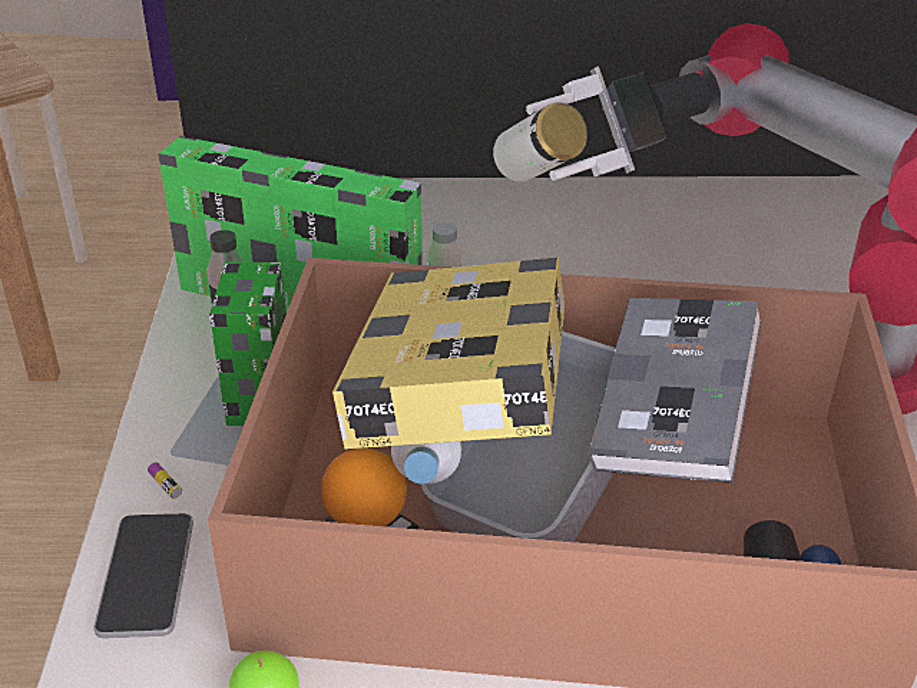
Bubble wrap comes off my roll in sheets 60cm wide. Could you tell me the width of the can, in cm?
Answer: Approximately 6.2cm
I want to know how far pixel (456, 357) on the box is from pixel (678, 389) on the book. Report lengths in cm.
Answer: Approximately 22.3cm
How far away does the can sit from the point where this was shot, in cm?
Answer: Approximately 130.5cm
